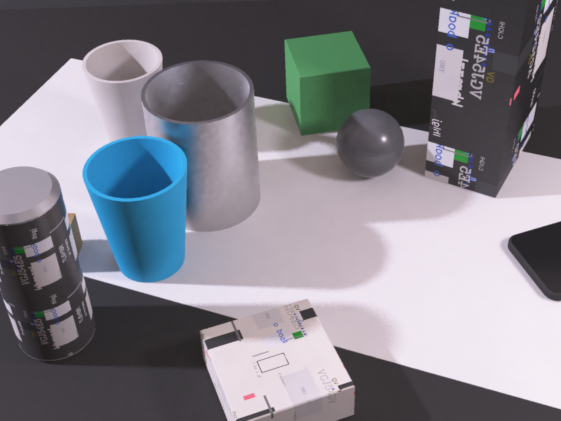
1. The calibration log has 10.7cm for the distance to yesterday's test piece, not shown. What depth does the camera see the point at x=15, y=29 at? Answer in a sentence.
It's about 95.8cm away.
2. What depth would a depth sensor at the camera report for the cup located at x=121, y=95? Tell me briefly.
Close to 73.3cm.
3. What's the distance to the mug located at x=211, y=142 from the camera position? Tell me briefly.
About 65.8cm from the camera.
